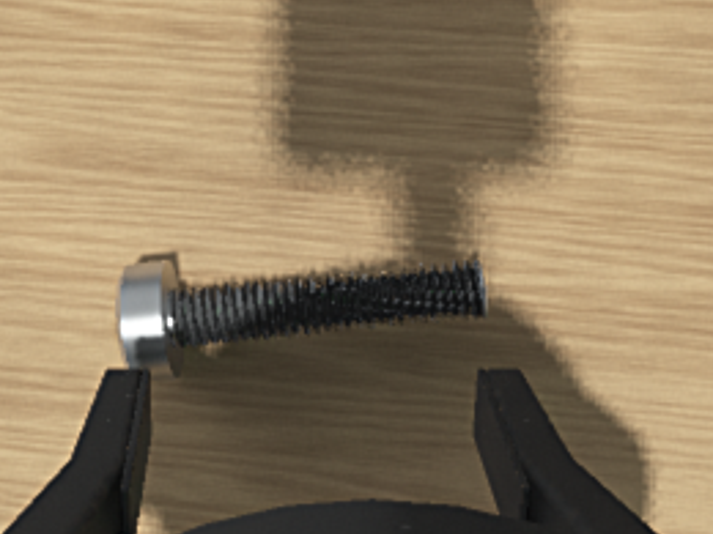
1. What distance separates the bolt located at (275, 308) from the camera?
About 21.6 cm.
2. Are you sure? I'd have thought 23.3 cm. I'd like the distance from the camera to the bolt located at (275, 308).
About 21.6 cm.
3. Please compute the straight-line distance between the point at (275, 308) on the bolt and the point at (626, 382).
About 7 cm.
